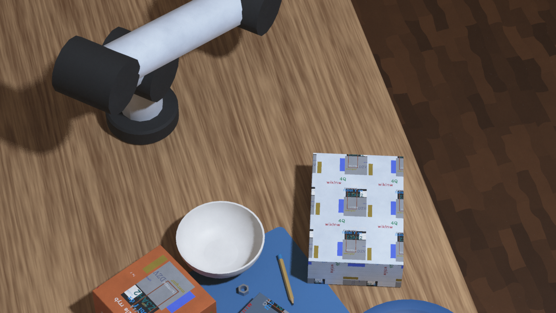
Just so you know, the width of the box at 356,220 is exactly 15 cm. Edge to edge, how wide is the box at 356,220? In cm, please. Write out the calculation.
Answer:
Actual size ≈ 15.0 cm (given)
No estimate is needed, so the answer is 15.0 cm.
